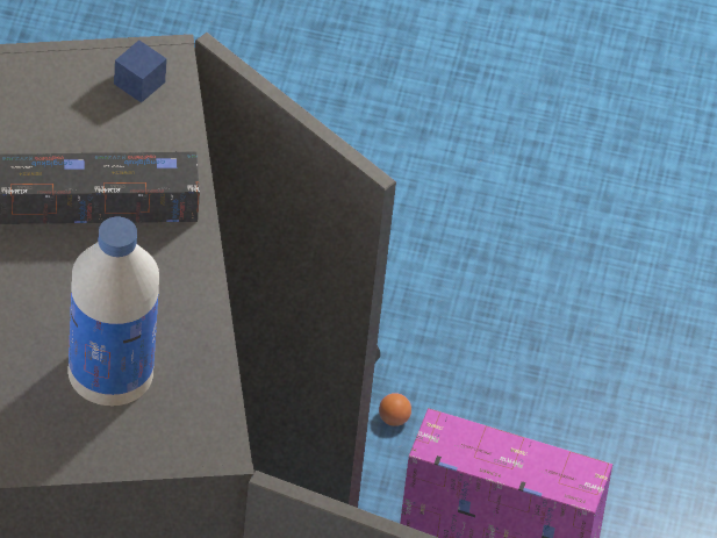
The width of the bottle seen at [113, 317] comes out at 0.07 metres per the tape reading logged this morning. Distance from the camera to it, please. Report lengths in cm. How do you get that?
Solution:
Actual size = 7.0 cm, as given
Edge pixels: (71, 309), (156, 313)
Size in pixels = √((156 - 71)² + (313 - 309)²) = 85 px
Focal length ≈ 5100 px
Distance from the camera = focal length × actual size / size in pixels = 5100 × 7.0 / 85 = 420.0 cm
